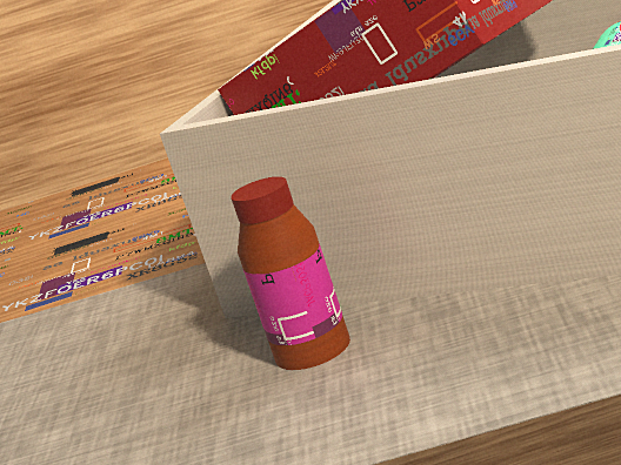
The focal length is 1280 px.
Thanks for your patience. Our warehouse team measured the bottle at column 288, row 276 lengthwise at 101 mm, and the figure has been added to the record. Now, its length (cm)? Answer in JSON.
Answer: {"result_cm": 10.1}
